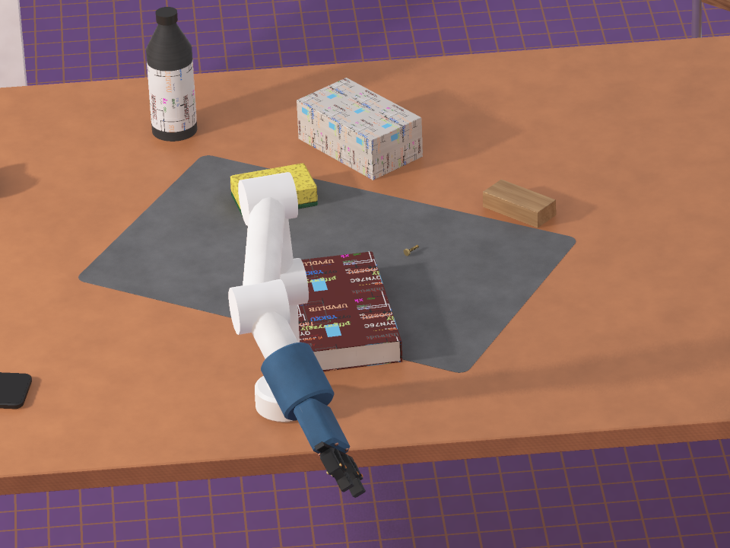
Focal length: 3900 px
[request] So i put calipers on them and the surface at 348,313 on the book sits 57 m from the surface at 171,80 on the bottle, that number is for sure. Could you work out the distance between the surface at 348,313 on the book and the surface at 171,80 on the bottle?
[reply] About 57 centimeters, going by the photo. Is 57 m a typo?
